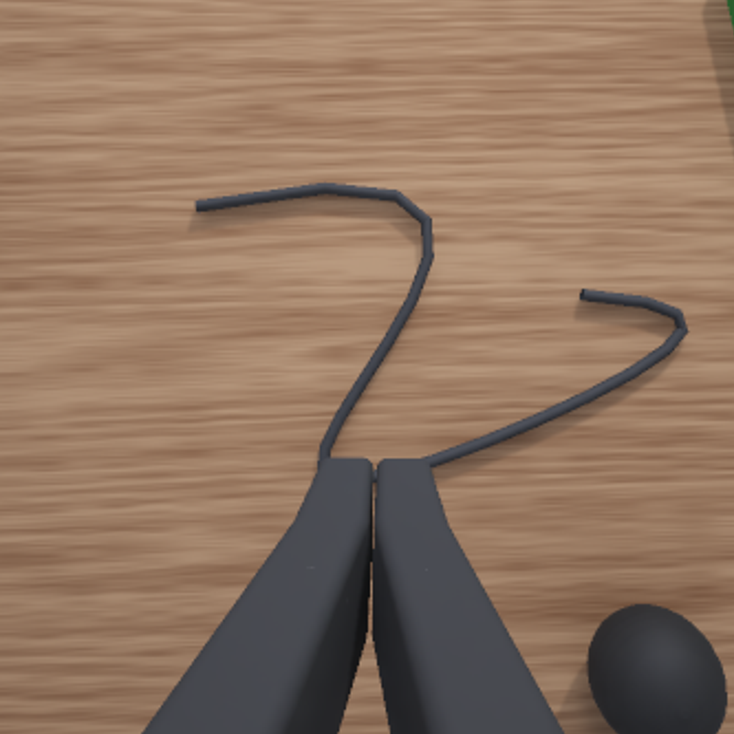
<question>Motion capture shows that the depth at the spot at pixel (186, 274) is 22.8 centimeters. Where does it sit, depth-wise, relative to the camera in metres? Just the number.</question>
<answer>0.228</answer>
